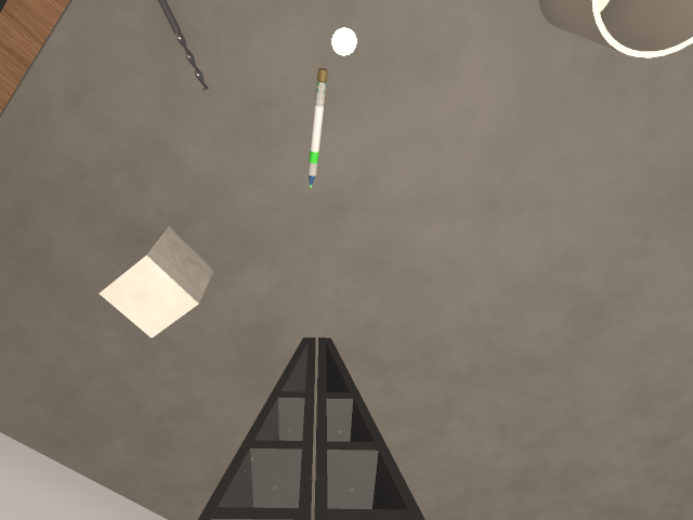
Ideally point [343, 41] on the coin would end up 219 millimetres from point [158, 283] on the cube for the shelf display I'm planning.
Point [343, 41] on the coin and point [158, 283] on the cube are 227 millimetres apart.
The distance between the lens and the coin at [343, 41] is 333 millimetres.
